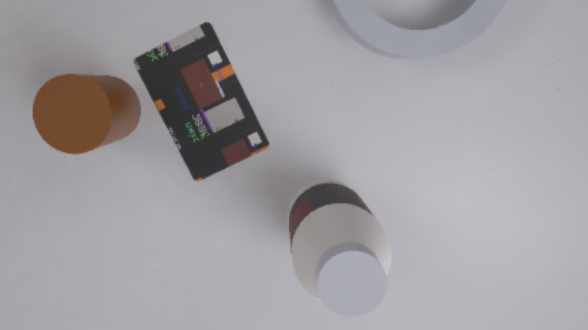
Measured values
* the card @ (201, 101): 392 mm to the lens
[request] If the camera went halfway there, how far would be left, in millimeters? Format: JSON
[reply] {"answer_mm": 196}
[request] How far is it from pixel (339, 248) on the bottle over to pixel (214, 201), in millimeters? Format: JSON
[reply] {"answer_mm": 154}
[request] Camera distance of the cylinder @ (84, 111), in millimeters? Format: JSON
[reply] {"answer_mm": 321}
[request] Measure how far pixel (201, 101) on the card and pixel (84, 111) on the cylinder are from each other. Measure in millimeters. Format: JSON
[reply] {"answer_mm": 93}
